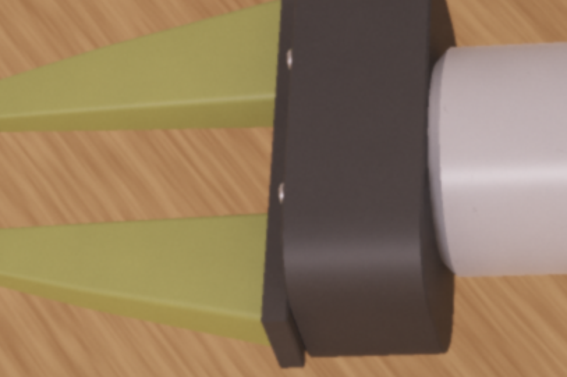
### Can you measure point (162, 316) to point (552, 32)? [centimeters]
37.4

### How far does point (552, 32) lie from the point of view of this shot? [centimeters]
111.5

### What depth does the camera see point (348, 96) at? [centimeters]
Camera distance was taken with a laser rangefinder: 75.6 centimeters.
75.6

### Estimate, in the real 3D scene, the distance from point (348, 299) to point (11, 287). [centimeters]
8.3

